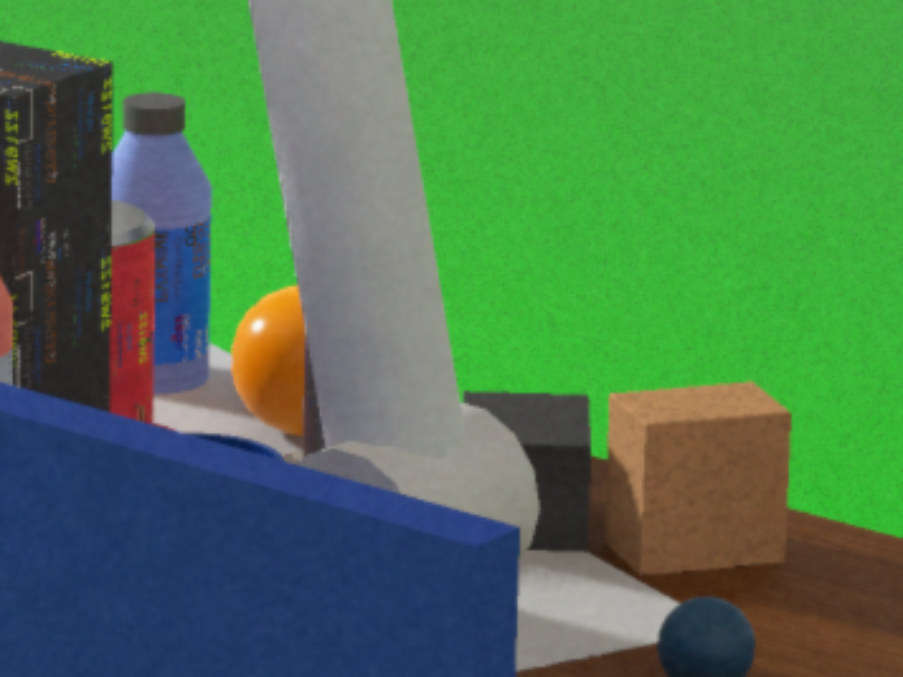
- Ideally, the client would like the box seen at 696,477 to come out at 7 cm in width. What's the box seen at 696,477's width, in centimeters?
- 8 cm
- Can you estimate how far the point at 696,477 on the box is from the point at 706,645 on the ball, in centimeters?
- 16 cm
